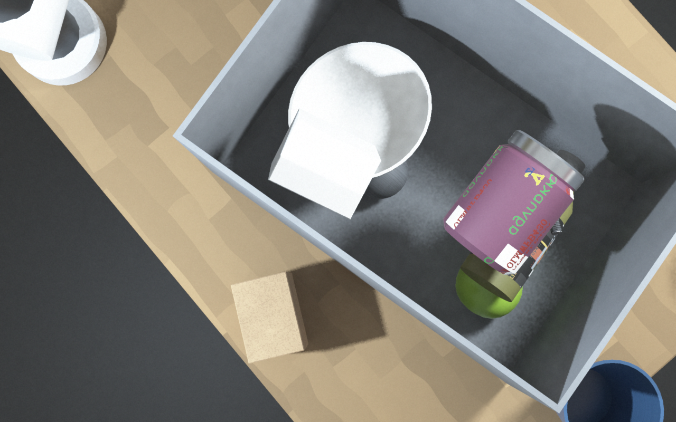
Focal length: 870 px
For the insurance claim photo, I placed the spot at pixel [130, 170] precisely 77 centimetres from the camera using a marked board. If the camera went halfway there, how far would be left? 38.5 centimetres
